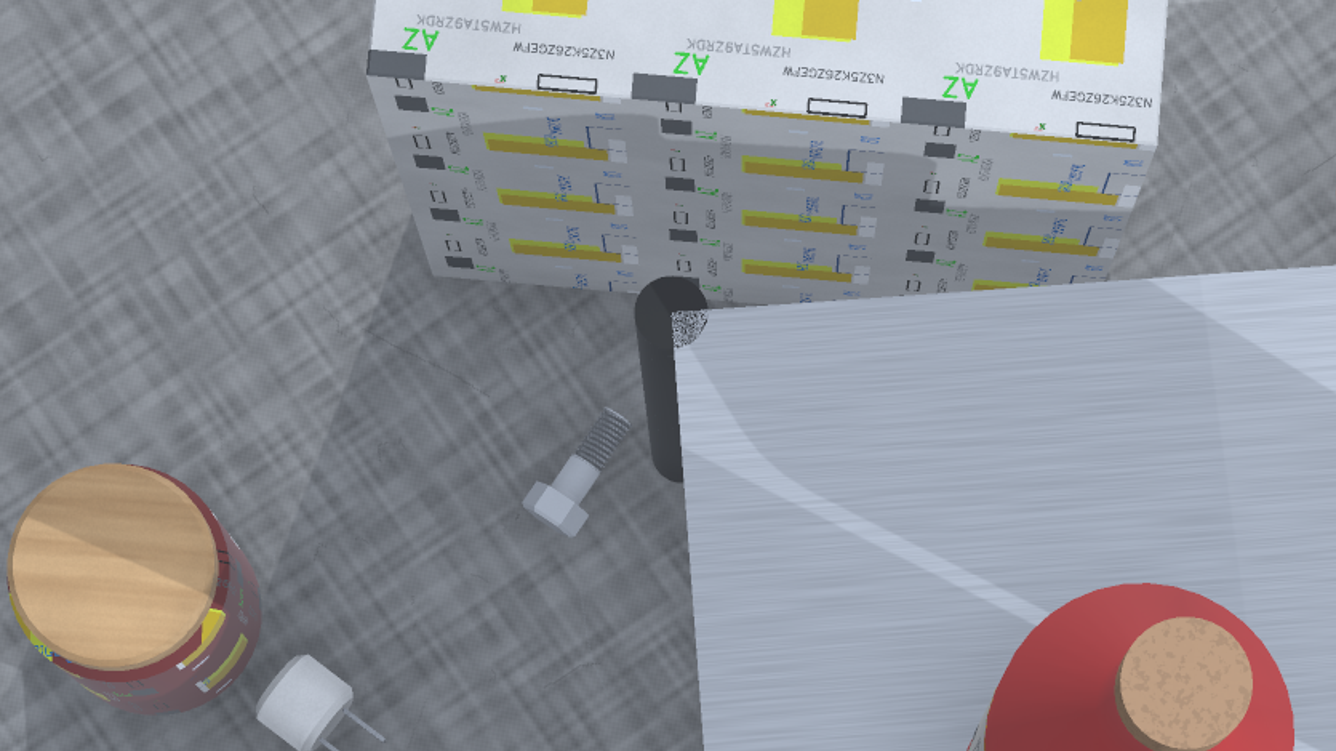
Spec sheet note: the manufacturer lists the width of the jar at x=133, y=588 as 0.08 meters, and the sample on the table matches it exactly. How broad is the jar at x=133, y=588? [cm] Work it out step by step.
Actual size = 8.0 cm, as given
So the width is 8.0 cm.
